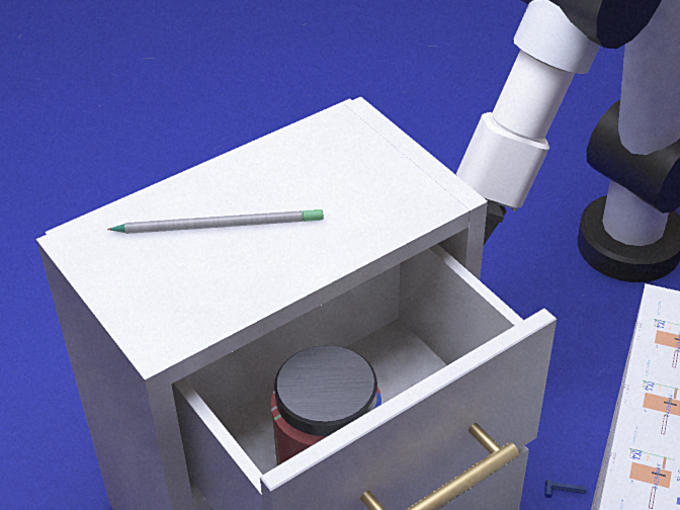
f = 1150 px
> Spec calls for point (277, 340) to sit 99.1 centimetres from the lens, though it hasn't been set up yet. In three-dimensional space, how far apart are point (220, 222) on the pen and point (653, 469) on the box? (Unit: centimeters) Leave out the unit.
32.9
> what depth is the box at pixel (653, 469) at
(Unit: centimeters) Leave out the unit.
66.5
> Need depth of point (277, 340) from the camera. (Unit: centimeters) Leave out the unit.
85.3
